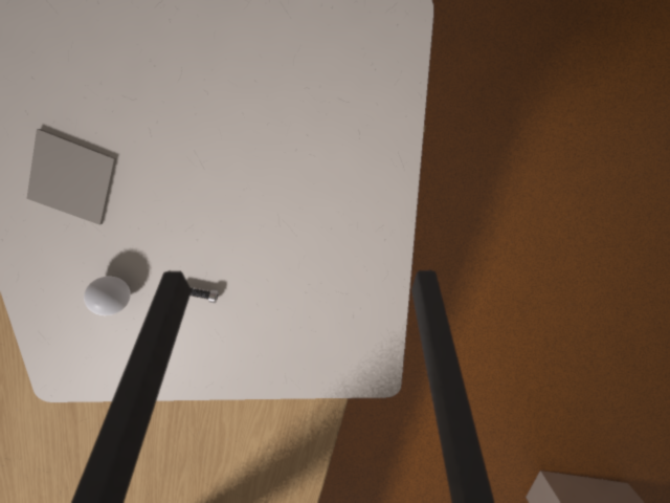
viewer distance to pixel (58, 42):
25.8 cm
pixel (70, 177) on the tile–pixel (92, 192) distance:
1.9 cm
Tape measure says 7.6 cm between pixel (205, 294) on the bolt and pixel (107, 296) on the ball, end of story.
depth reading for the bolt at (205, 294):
31.6 cm
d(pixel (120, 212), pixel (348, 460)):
141 cm
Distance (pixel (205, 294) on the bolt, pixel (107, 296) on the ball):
7.6 cm
